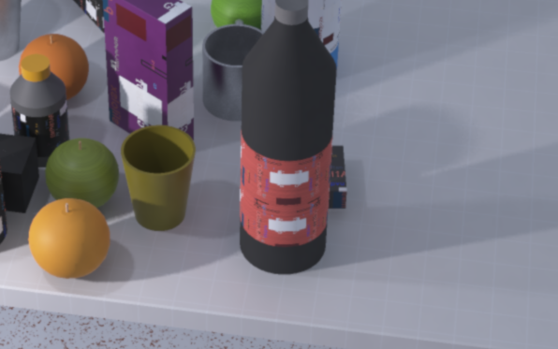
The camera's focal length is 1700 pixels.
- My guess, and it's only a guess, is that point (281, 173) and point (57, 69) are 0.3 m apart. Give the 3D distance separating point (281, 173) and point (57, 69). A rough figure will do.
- 0.4 m
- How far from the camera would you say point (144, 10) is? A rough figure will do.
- 1.7 m
